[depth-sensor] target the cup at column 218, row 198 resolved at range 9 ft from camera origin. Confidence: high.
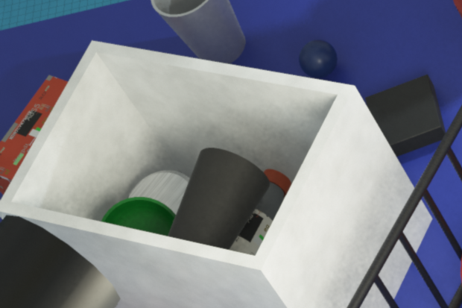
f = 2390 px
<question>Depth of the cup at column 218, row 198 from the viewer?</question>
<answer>9 ft.</answer>
